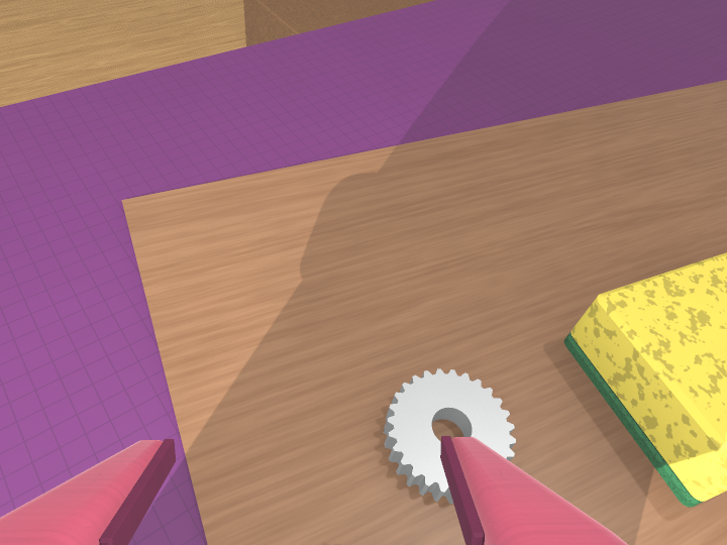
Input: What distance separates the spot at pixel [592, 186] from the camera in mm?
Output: 288 millimetres
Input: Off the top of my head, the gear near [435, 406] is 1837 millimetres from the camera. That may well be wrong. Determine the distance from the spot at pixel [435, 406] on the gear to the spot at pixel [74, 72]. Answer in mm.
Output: 1805 millimetres
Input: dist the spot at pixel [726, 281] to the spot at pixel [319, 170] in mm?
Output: 186 millimetres
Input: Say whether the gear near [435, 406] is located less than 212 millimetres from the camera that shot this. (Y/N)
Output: Y
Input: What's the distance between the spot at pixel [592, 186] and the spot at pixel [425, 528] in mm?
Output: 206 millimetres
